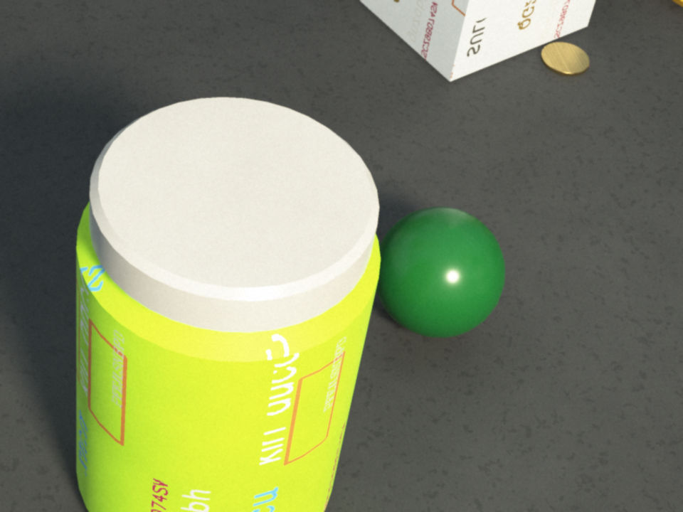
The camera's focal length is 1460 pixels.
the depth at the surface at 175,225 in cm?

33.8 centimetres

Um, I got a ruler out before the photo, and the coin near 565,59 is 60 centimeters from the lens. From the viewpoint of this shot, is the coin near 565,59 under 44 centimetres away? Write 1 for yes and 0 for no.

0

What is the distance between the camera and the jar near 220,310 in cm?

33.2 centimetres

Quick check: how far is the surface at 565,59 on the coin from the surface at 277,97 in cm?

12.4 centimetres

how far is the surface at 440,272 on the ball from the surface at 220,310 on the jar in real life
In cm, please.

13.9 centimetres

